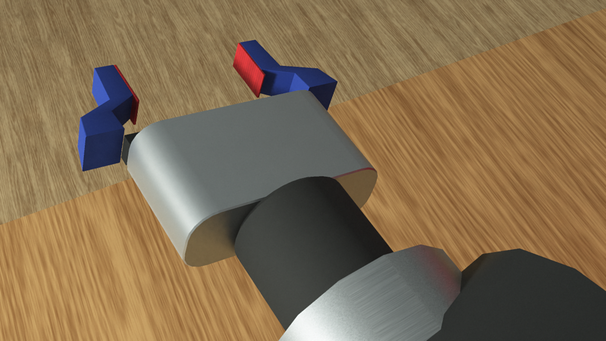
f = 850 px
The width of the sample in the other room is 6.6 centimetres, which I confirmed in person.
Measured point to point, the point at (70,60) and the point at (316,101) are 198 centimetres apart.
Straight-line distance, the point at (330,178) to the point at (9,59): 210.9 centimetres.
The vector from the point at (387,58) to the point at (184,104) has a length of 52.8 centimetres.
